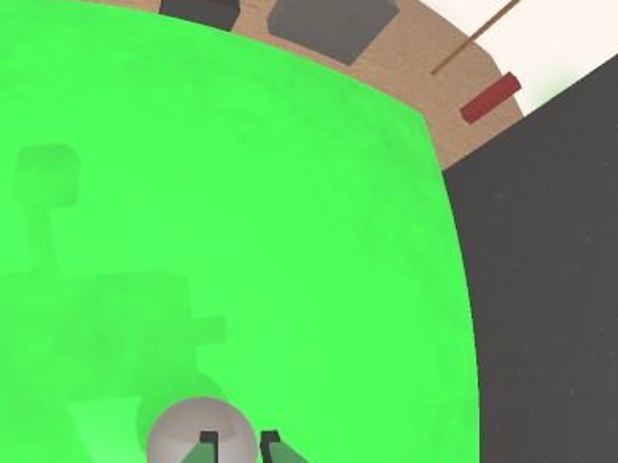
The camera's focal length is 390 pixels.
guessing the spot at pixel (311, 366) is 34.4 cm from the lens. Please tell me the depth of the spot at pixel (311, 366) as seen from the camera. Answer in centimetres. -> 29.4
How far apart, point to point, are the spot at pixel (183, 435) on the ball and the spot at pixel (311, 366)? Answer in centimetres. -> 14
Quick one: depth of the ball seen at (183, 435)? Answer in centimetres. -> 16.9
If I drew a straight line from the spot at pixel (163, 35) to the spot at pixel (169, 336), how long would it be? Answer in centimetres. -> 31.4
